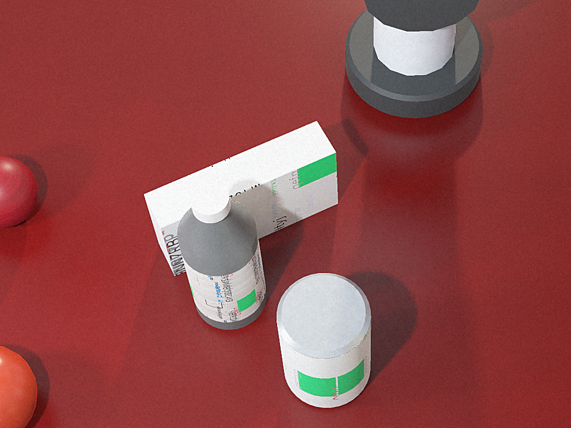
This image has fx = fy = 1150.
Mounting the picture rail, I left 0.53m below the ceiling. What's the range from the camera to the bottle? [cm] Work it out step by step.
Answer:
Actual size ≈ 6.2 cm
Edges: (184, 265), (259, 245)
Size in pixels = sqrt((259 - 184)^2 + (265 - 245)^2) = 78 px
Distance from the camera = focal length * actual size / size in pixels = 1150 * 6.2 / 78 = 91.4 cm
